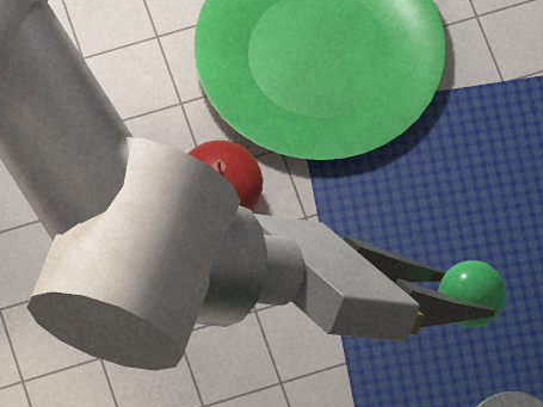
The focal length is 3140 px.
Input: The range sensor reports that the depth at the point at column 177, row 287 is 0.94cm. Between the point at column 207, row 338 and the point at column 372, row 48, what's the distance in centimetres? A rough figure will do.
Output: 25cm
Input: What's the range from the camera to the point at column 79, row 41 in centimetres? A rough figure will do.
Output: 227cm
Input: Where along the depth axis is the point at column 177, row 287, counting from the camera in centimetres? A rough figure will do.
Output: It looks closer to 180cm, so I'd double-check that 0.94cm.
